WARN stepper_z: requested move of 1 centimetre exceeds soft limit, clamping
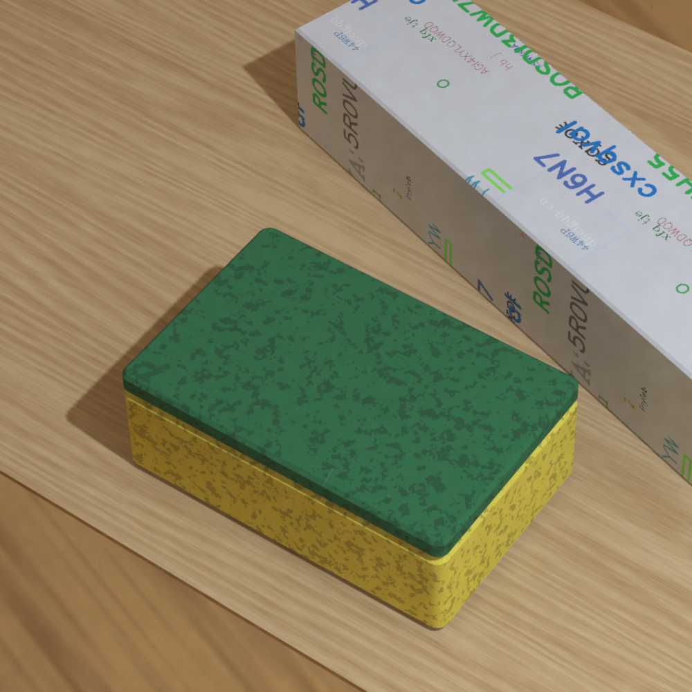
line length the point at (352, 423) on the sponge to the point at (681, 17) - 21 centimetres
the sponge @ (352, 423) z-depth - 64.1 centimetres
